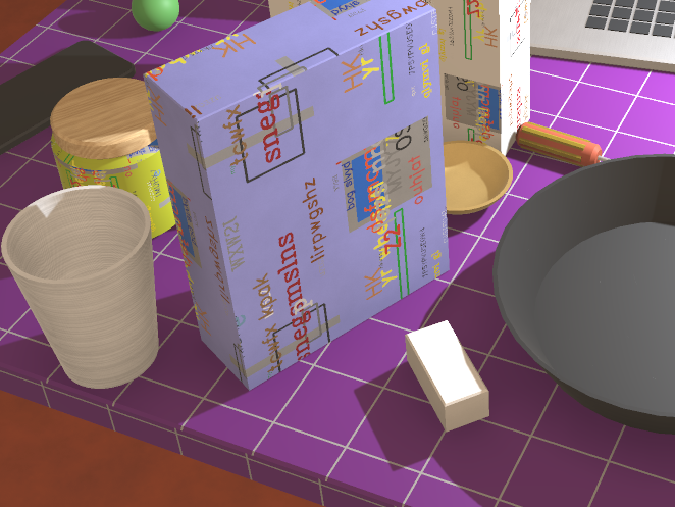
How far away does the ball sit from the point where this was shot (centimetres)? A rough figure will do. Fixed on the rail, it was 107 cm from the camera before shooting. Seen from the camera, the ball lies at a depth of 107 cm.
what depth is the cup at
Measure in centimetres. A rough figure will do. Seen from the camera, the cup lies at a depth of 75 cm.
